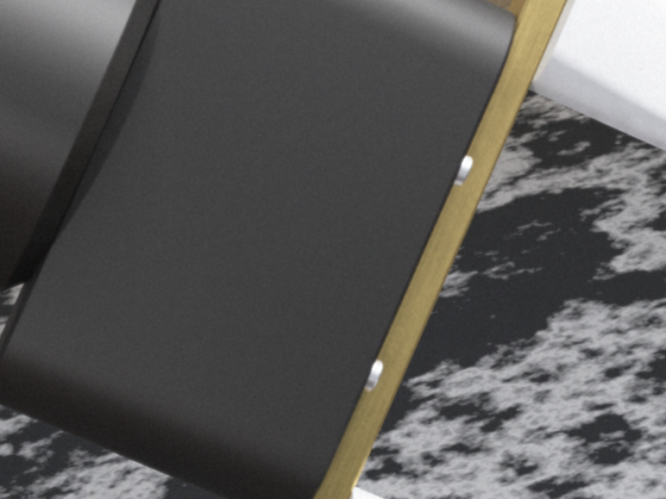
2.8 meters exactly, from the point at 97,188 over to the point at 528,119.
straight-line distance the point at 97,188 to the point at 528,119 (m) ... 2.8
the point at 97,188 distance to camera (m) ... 0.315
